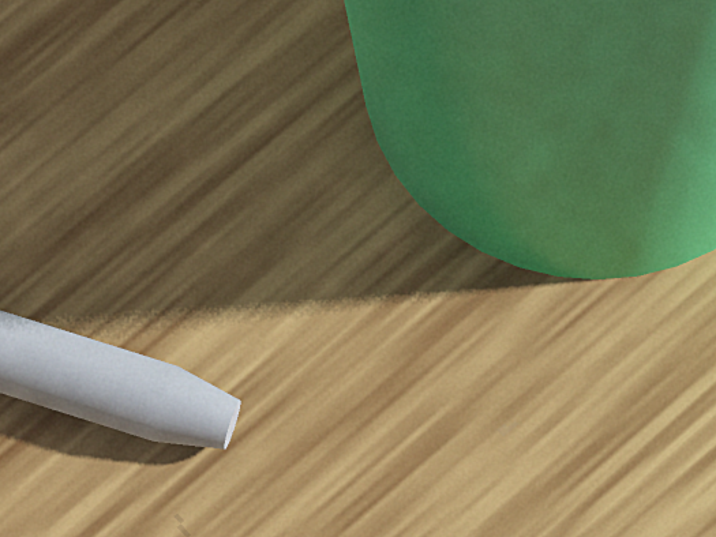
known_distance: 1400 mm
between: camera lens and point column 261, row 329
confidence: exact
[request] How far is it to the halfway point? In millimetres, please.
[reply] 700
